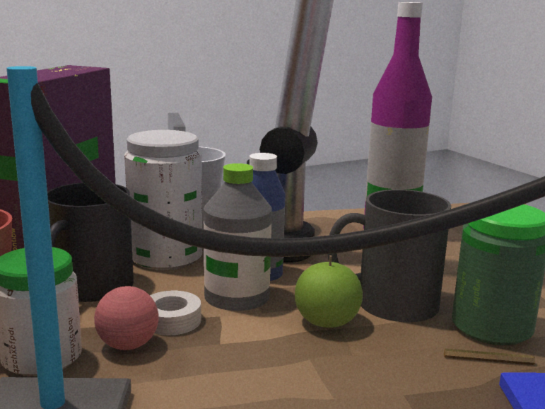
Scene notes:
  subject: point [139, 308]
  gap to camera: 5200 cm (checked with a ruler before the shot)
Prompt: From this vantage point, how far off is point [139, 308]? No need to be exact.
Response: Roughly 58 cm. The 5200 cm figure must have the wrong number or unit.

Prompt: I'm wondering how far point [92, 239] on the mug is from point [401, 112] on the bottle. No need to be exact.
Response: Roughly 41 cm

